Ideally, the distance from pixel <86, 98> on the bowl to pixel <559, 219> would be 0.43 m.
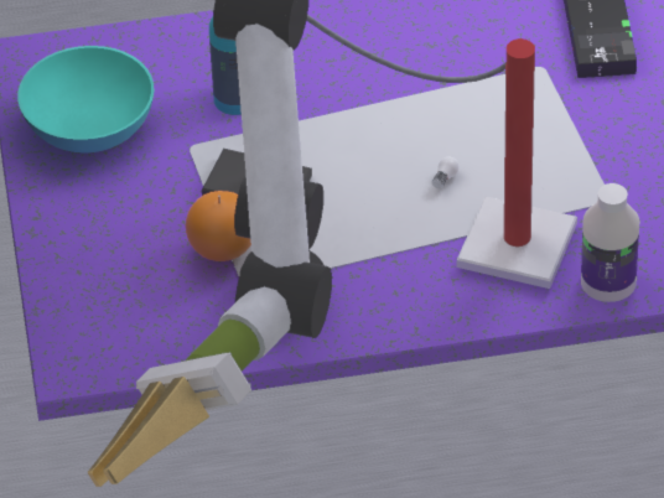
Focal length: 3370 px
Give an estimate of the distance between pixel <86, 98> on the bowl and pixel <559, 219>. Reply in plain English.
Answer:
roughly 0.56 m
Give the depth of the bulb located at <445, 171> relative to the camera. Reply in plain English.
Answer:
3.63 m, roughly.
